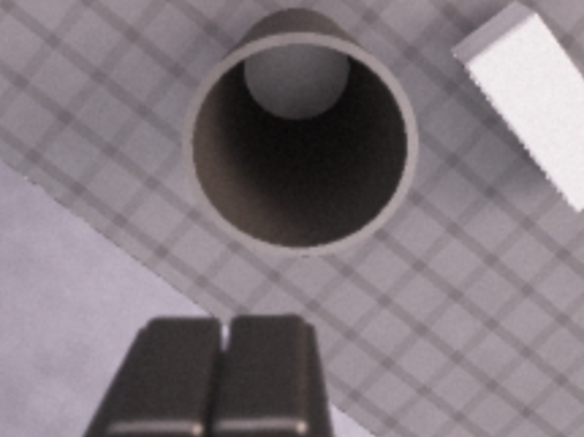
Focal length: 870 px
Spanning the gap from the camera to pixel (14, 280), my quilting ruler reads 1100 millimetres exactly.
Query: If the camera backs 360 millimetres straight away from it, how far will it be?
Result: Going by the figure you gave, it's 1460 millimetres.
